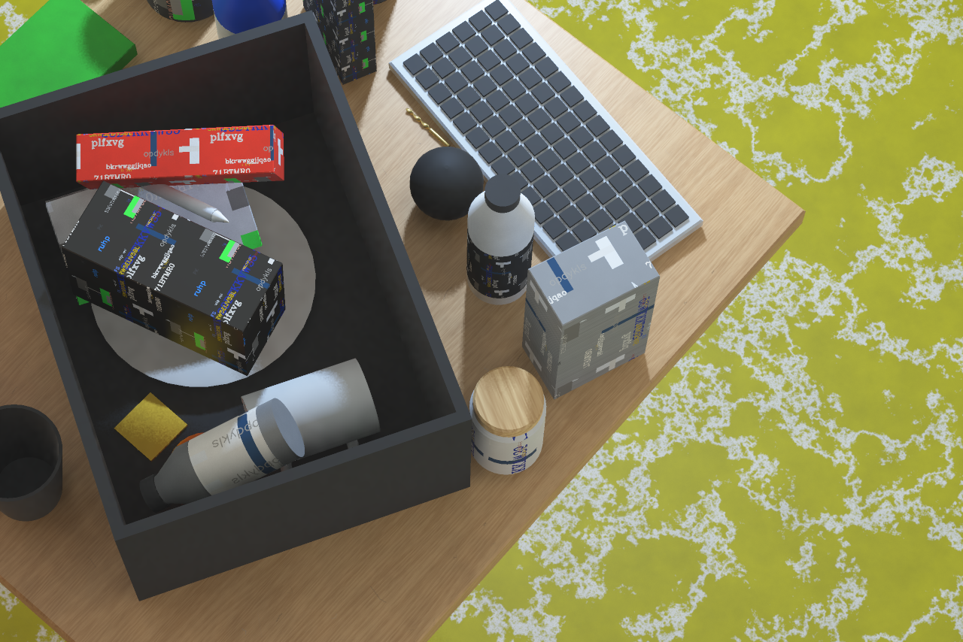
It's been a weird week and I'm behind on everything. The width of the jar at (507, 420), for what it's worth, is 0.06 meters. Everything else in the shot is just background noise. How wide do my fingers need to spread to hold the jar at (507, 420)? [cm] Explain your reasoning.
True size ≈ 6.0 cm (as stated)
Answer: 6.0 cm
